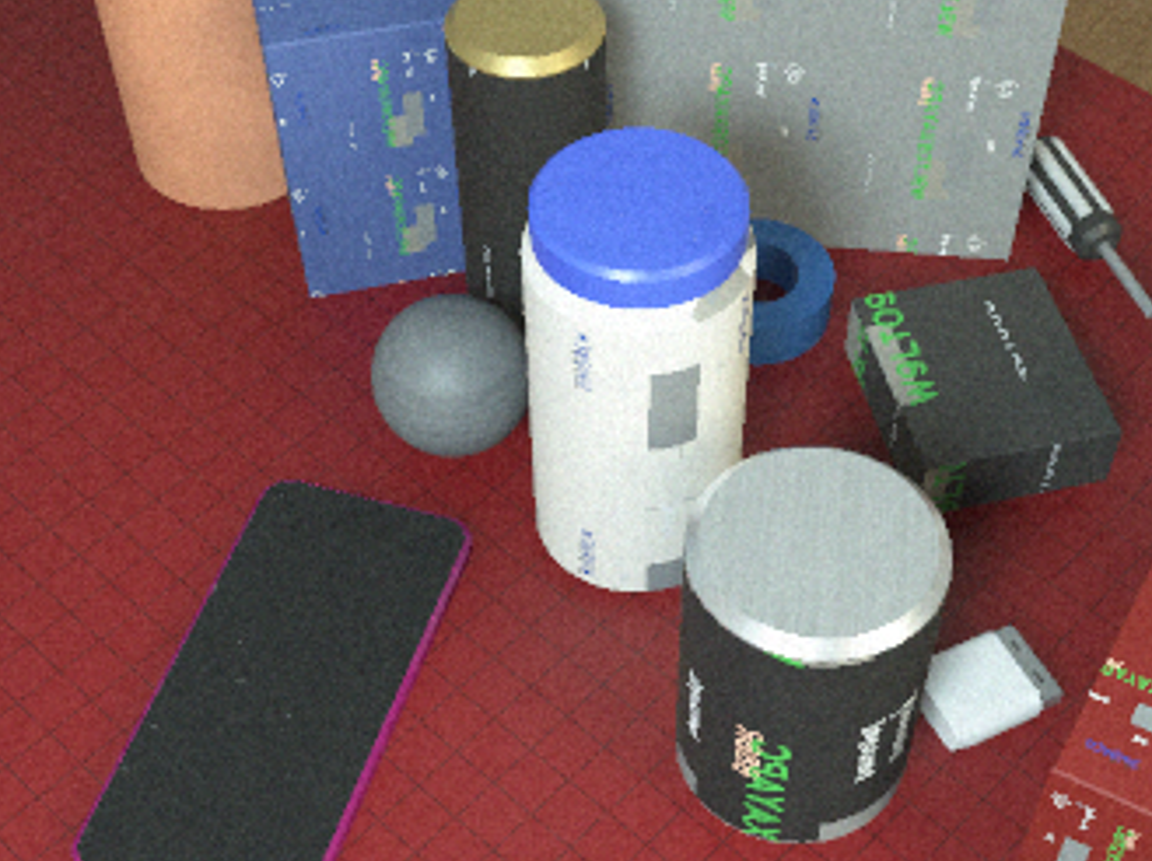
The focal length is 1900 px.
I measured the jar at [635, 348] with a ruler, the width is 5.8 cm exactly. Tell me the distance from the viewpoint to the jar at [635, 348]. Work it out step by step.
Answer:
True span = 5.8 cm, as given
Edges: (526, 360), (747, 360)
Span in the image = 747 - 526 = 221 px
Depth = focal length * true span / span in the image = 1900 * 5.8 / 221 = 49.9 cm
